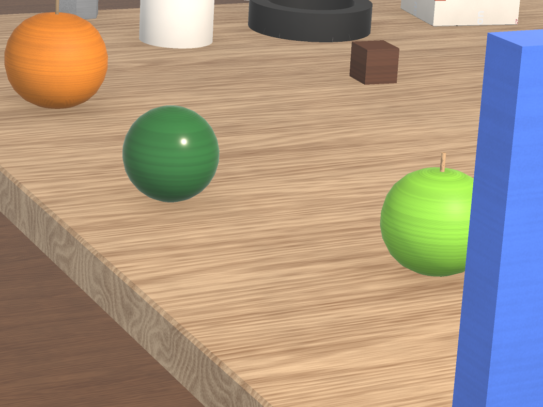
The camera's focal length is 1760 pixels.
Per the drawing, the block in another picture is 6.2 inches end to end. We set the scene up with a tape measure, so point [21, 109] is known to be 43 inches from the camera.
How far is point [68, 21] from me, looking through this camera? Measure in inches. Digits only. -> 42.3
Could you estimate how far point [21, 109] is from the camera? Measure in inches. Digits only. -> 43
